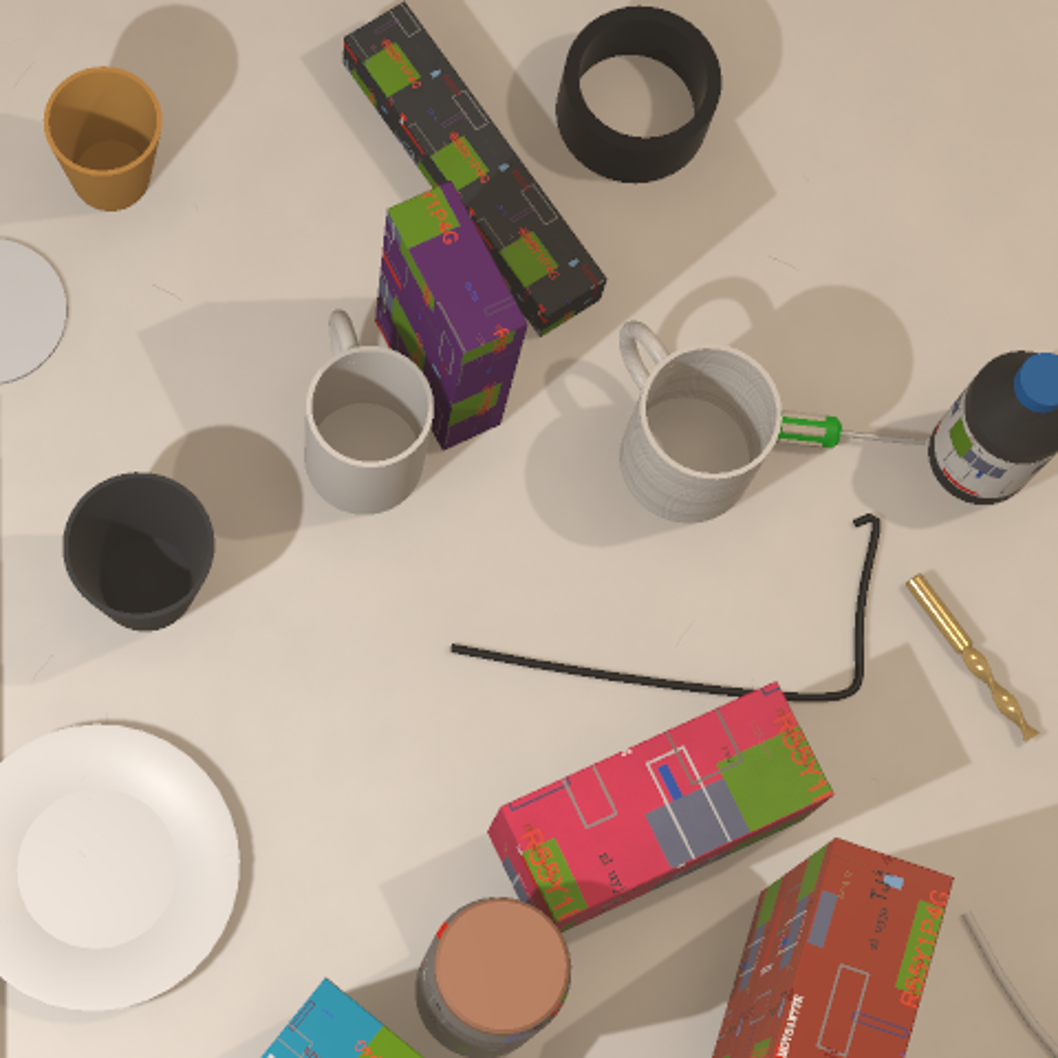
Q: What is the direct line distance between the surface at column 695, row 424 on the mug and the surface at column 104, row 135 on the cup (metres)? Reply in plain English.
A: 0.39 meters or so.
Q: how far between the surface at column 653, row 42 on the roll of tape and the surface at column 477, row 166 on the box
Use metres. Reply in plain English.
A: About 0.14 meters, straight-line.
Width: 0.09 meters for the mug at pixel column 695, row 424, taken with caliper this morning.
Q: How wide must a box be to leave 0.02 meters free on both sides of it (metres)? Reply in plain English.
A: It works out to 0.13 meters.
